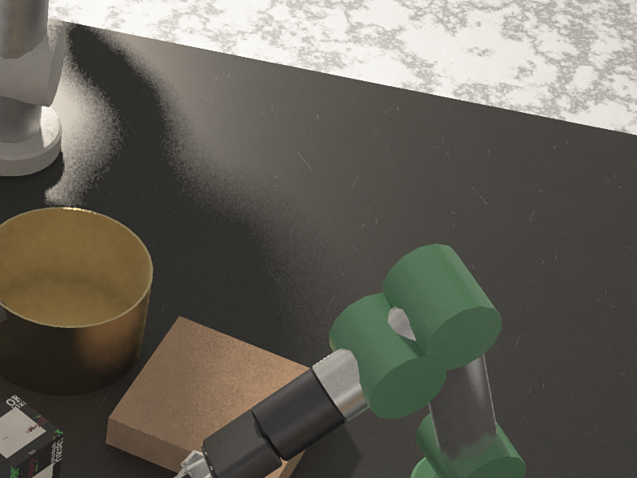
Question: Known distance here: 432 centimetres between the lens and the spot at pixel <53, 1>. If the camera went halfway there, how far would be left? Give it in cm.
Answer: 216 centimetres.

